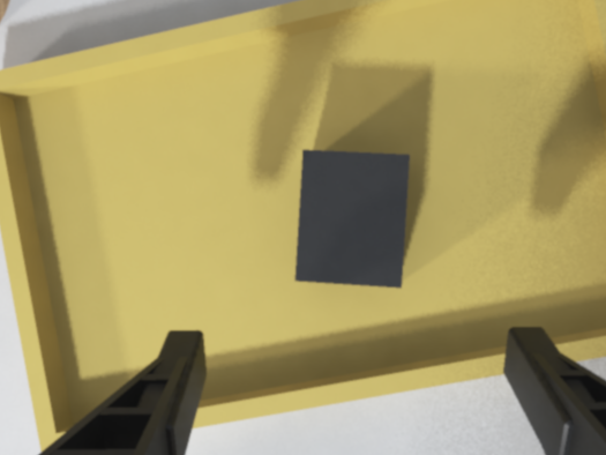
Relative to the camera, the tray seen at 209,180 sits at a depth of 7.1 inches.
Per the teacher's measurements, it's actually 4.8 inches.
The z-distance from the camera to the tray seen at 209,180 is 4.8 inches.
